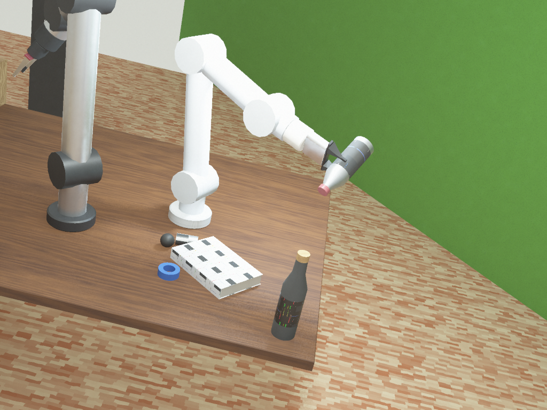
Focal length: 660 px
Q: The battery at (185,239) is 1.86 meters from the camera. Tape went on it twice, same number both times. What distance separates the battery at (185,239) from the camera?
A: 1.86 meters
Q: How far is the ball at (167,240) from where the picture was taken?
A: 1.83 meters
